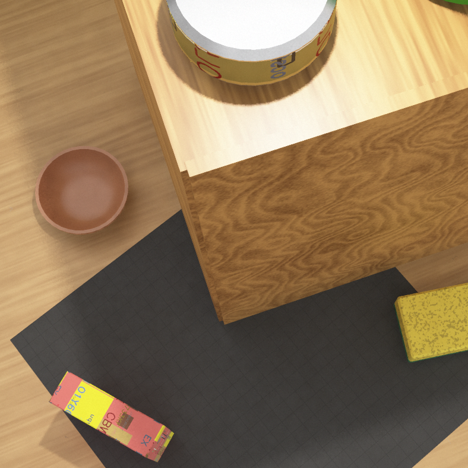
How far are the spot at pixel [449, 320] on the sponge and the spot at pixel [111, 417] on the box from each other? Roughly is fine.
roughly 30 cm
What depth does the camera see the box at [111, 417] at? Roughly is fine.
roughly 72 cm
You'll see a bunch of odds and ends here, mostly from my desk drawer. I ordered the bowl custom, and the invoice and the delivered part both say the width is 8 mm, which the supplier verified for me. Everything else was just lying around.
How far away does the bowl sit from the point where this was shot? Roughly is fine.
roughly 85 cm
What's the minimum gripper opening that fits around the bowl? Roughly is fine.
Roughly 8 cm. The 8 mm figure must have the wrong number or unit.
